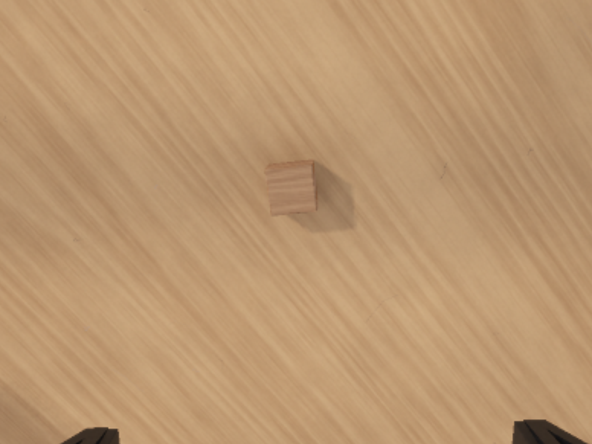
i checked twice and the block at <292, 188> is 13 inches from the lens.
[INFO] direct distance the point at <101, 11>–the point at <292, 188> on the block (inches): 5.9
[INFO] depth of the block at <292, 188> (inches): 13
